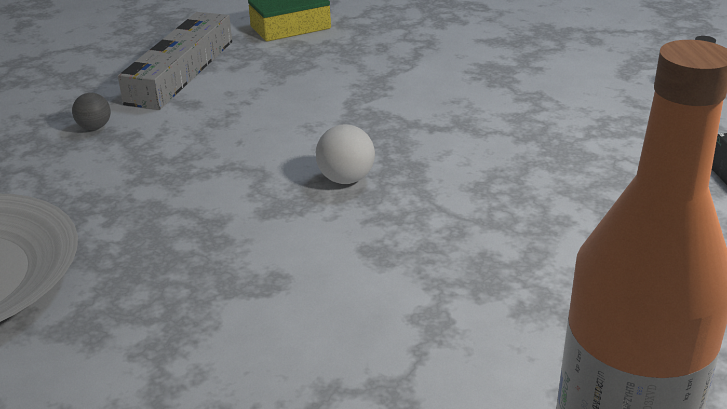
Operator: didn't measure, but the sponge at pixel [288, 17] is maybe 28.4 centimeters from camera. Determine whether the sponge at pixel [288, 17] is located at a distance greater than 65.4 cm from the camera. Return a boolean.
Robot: true
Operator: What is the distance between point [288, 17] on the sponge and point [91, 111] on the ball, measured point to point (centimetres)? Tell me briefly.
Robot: Straight-line distance, point [288, 17] on the sponge to point [91, 111] on the ball: 31.7 cm.
